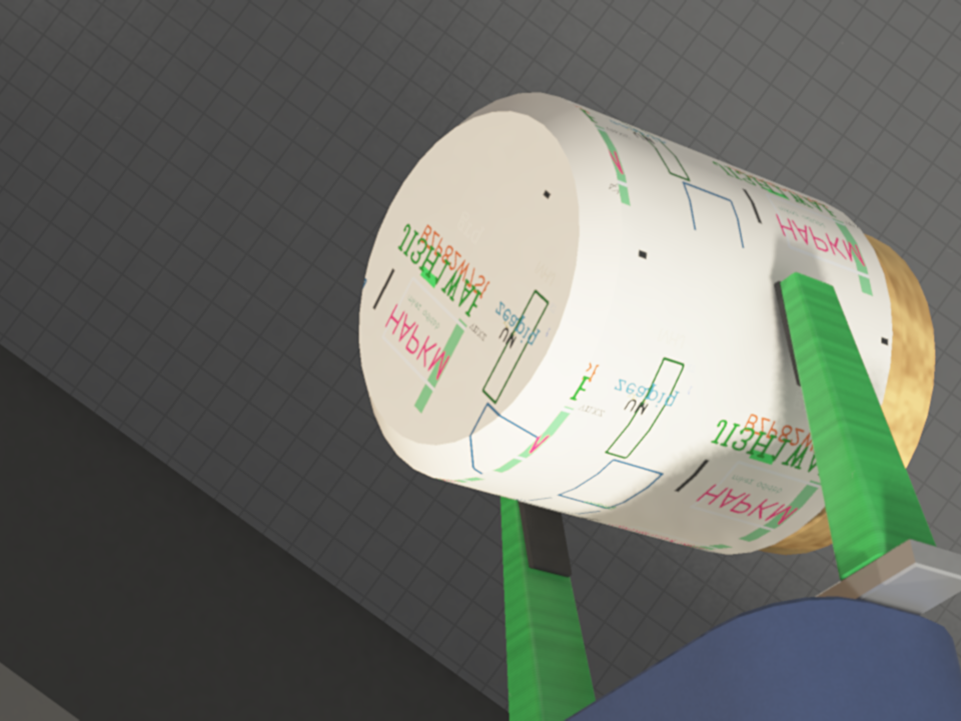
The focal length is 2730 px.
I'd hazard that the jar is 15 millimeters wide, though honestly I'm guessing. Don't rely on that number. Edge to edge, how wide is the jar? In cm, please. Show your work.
Depth ≈ 58.7 cm
Edge pixels: (598, 521), (698, 152)
Span in pixels = √((698 − 598)² + (521 − 152)²) = 382 px
Actual span = depth × span in pixels ÷ focal length = 58.7 × 382 ÷ 2730 = 8.2 cm
